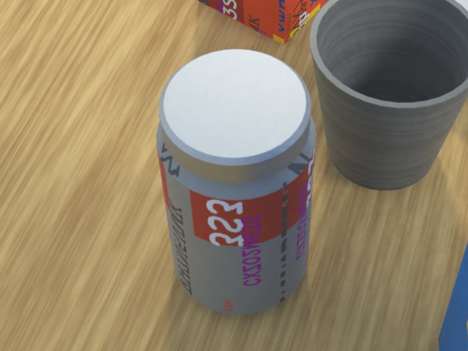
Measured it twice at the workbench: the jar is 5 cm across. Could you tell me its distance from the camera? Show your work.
Physical size = 5.0 cm, as given
Edges: (161, 177), (312, 186)
Size in the image = √((312 − 161)² + (186 − 177)²) = 151 px
Focal length ≈ 960 px
Depth = focal length × physical size ÷ size in the image = 960 × 5.0 ÷ 151 = 31.8 cm
